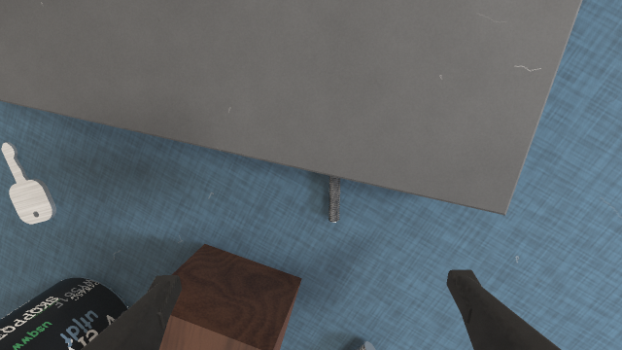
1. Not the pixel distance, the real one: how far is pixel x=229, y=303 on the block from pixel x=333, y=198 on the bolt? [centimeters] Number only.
7
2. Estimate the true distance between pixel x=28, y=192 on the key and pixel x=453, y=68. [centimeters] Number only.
24.4
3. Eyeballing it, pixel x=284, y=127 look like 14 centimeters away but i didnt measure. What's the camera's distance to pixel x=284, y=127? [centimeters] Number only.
13.4
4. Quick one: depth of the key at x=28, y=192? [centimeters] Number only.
22.5
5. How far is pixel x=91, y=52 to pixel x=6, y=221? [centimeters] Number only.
16.7
